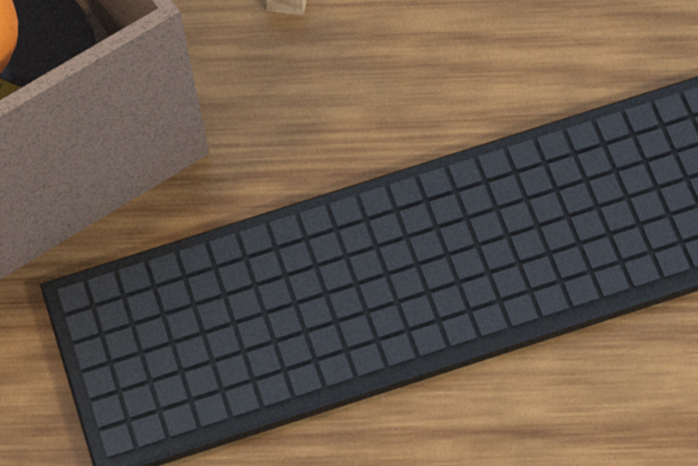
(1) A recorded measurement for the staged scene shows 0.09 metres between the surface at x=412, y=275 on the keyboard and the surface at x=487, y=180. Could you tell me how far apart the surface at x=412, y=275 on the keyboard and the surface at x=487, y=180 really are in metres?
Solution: 0.09
